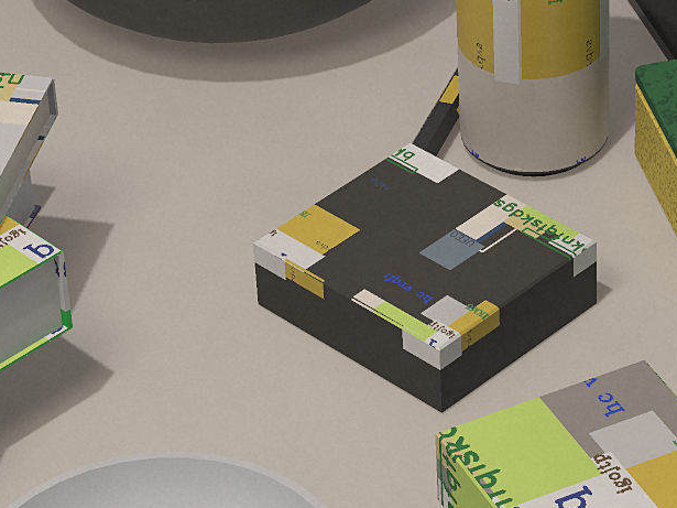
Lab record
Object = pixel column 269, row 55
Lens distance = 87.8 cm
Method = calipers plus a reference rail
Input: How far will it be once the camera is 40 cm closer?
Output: 47.8 cm
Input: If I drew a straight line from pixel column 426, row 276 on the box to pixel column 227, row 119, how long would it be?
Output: 11 cm
